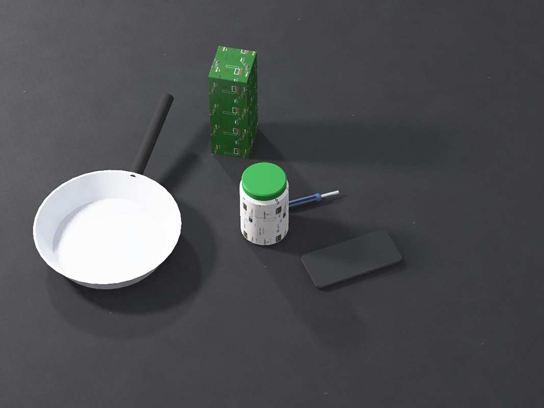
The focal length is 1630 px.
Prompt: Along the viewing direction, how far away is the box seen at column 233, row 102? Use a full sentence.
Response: The box seen at column 233, row 102 has a depth from the camera of 2.7 meters.

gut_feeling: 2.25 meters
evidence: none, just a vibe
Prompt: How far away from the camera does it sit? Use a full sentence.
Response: Seen from the camera, the box seen at column 233, row 102 lies at a depth of 2.7 meters.

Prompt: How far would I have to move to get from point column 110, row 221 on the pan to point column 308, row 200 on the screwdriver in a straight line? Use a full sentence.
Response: As the crow flies, point column 110, row 221 on the pan to point column 308, row 200 on the screwdriver is 0.33 meters.

